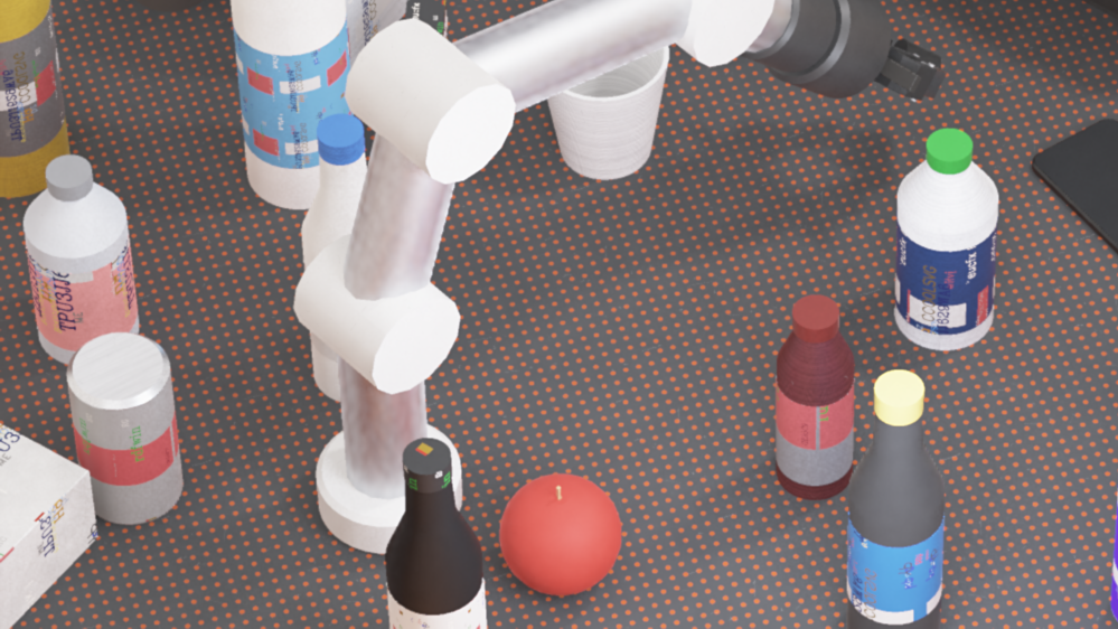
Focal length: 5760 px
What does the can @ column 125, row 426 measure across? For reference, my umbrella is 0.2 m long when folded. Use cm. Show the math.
Distance from the camera ≈ 370.1 cm
Endpoints: (75, 434), (176, 422)
Span in the image = √((176 − 75)² + (434 − 422)²) = 102 px
Actual span = distance from the camera × span in the image / focal length = 370.1 × 102 / 5760 = 6.6 cm
